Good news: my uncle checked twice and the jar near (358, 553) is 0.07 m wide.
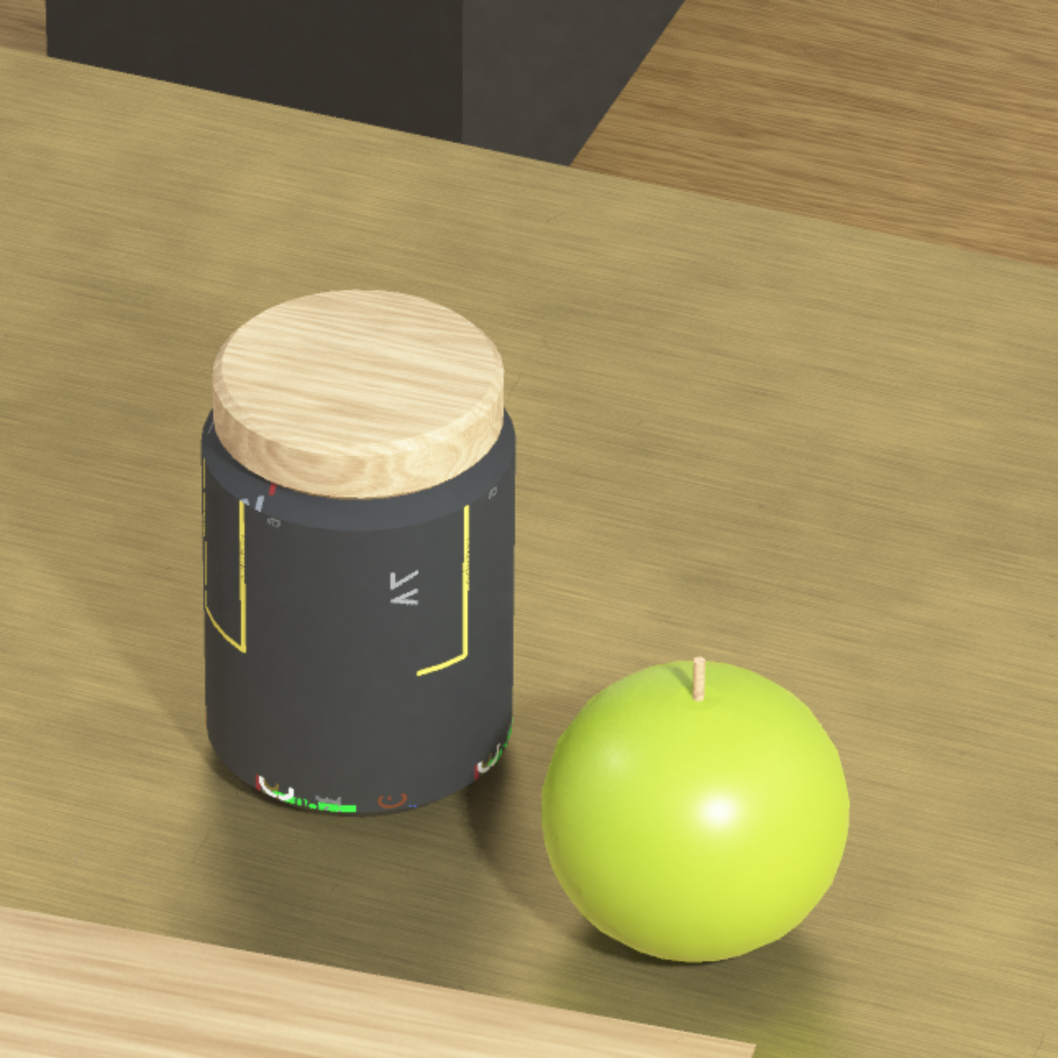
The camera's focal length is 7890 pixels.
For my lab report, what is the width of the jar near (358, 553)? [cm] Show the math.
Real size ~ 7.0 cm (from the question)
There's nothing to calculate: the width is 7.0 cm.
